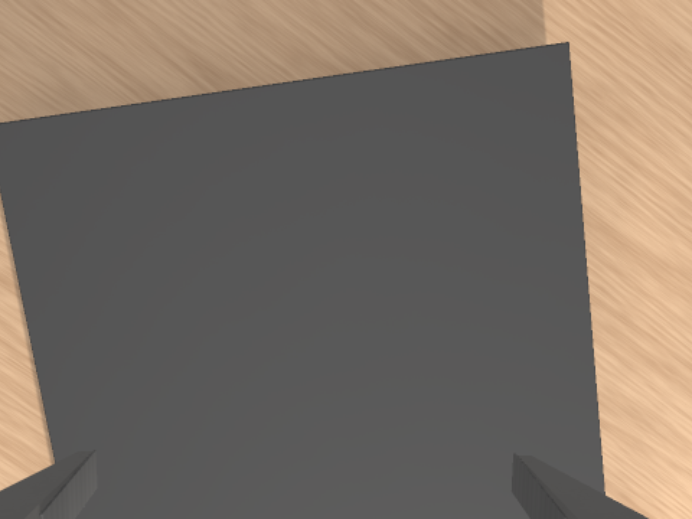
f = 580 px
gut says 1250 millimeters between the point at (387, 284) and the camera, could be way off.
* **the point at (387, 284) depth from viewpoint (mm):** 239
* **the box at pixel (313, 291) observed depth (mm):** 238
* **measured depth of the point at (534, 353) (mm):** 246
